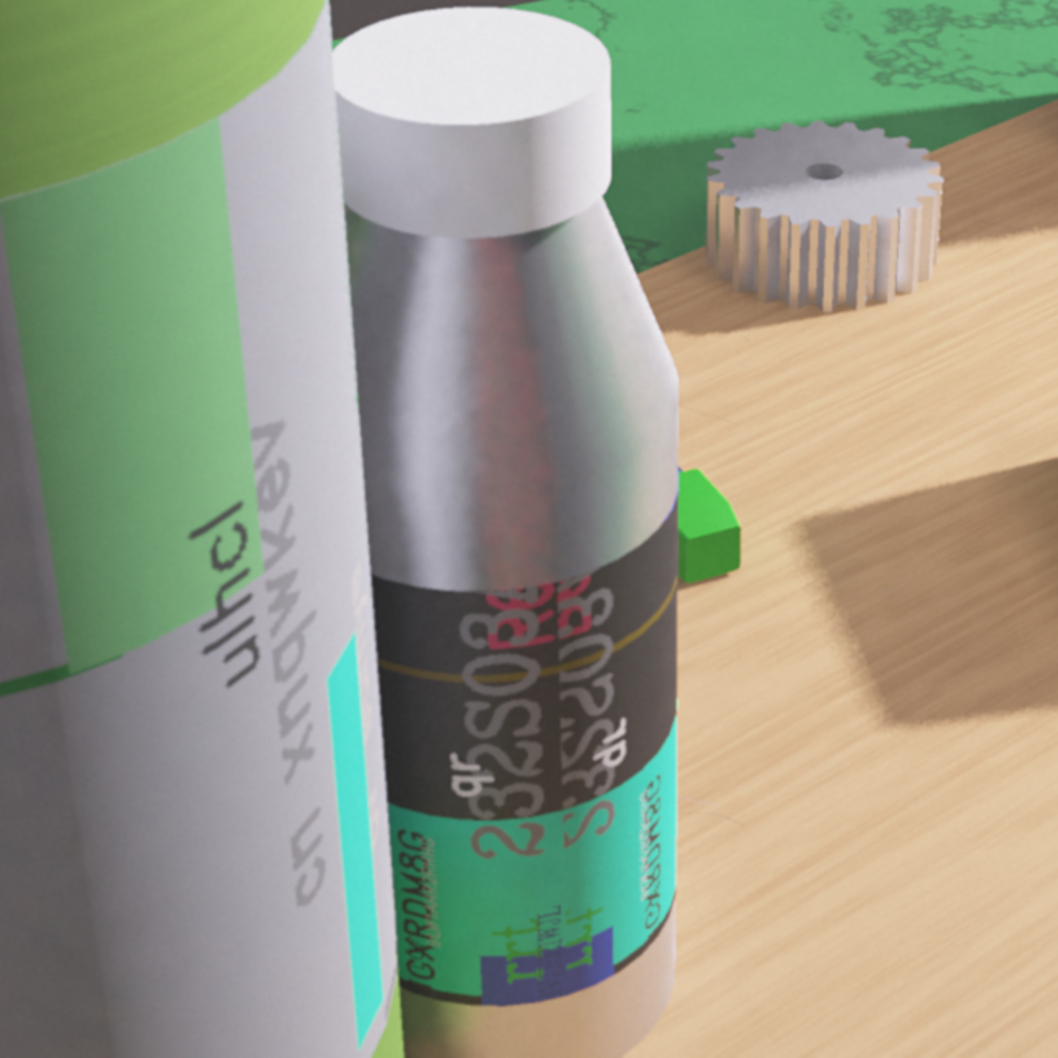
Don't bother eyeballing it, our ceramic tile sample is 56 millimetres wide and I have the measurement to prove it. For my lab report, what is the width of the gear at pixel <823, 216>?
~44 millimetres

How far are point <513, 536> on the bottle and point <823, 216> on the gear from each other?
~220 millimetres

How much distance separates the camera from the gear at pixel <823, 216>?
~495 millimetres

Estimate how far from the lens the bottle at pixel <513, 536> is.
~287 millimetres

